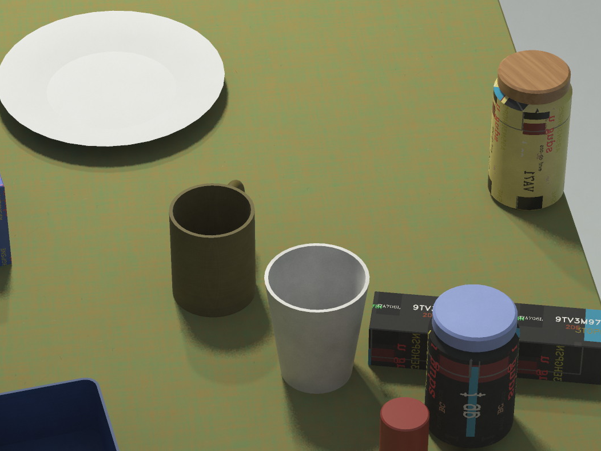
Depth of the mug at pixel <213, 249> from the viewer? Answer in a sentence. Seen from the camera, the mug at pixel <213, 249> lies at a depth of 2.01 meters.
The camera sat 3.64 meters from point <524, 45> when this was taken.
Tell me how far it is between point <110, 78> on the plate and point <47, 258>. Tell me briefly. Straight-line distance, point <110, 78> on the plate to point <47, 258>: 0.25 meters.
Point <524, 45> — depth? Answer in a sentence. Measured from the camera, point <524, 45> is 3.64 meters away.
